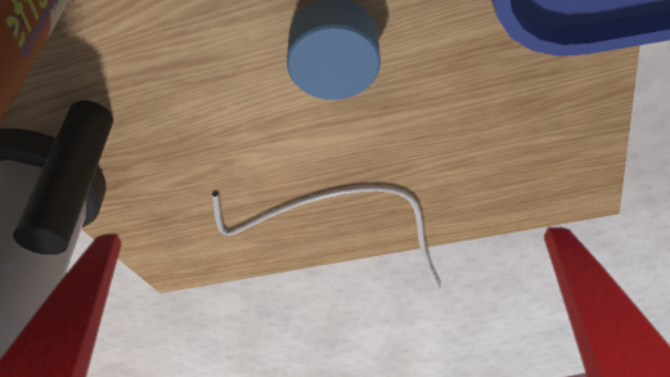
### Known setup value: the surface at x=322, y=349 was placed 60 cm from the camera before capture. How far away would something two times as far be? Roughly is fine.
120 cm

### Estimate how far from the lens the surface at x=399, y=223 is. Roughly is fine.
41 cm

